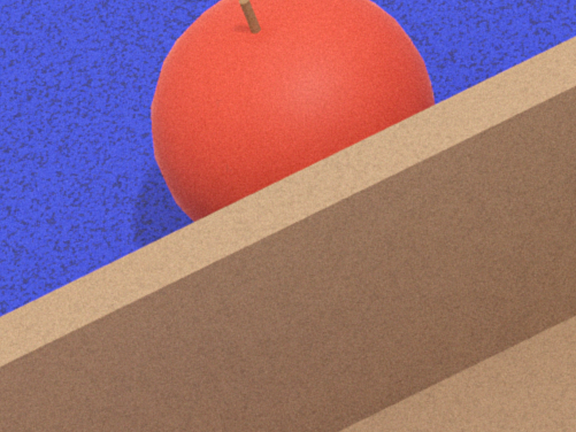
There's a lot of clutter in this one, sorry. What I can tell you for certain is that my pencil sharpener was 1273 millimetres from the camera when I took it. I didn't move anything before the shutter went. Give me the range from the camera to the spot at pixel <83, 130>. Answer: The spot at pixel <83, 130> is at a depth of 611 millimetres.
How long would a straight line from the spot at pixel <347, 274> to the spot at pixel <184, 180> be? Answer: The distance from the spot at pixel <347, 274> to the spot at pixel <184, 180> is 63 millimetres.
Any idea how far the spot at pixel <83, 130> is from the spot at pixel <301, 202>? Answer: From the spot at pixel <83, 130> to the spot at pixel <301, 202> it is 159 millimetres.
